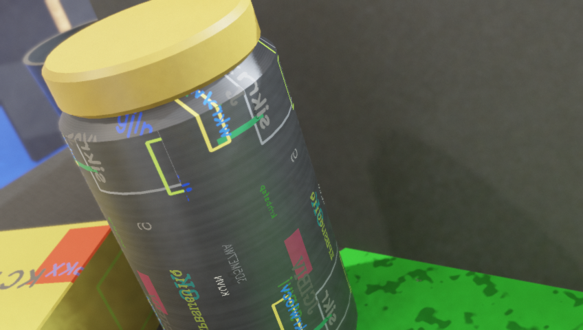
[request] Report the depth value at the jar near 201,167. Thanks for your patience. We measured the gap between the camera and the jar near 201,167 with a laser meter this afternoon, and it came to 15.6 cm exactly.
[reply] 15.6 cm.
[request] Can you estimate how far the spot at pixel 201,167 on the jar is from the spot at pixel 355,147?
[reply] 7.9 cm.
